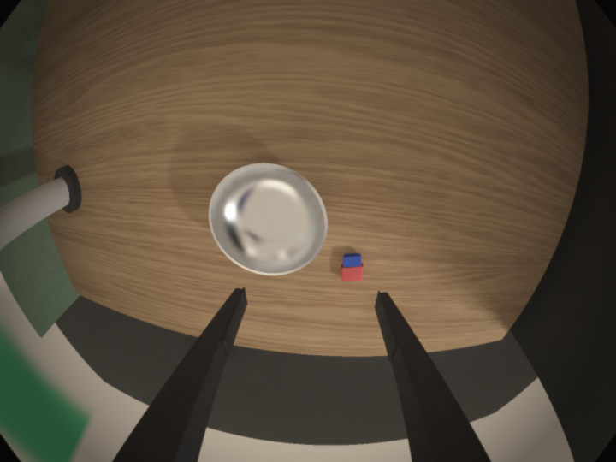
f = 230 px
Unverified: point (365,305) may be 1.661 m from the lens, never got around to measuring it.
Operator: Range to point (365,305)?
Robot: Point (365,305) sits 0.323 m from the camera.
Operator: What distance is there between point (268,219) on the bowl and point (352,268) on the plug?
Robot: Between point (268,219) on the bowl and point (352,268) on the plug, the distance is 0.12 m.
